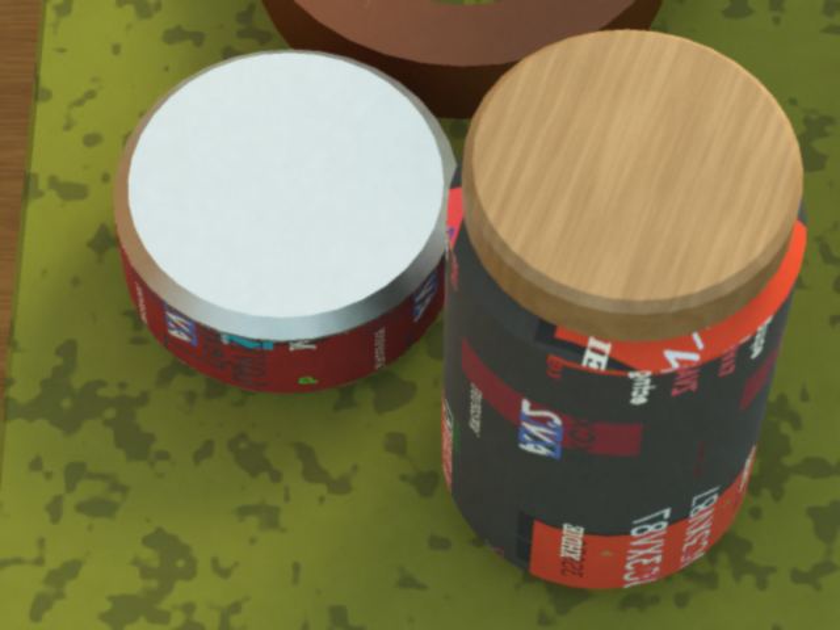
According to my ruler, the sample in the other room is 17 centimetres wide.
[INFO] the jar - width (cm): 7.3
